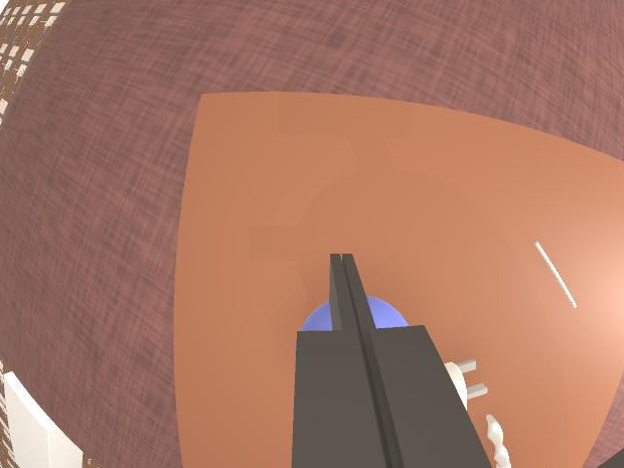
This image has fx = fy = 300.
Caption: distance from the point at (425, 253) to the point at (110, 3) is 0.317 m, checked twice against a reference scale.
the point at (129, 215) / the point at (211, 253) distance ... 0.062 m
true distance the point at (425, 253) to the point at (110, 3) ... 0.317 m
